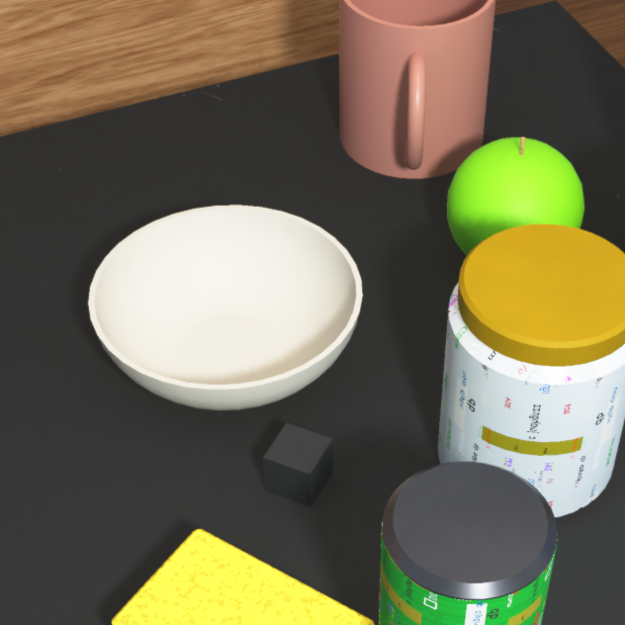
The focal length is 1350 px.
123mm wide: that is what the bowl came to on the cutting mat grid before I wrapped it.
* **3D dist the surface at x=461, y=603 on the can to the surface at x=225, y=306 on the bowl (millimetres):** 285
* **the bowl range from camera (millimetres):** 672
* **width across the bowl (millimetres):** 123
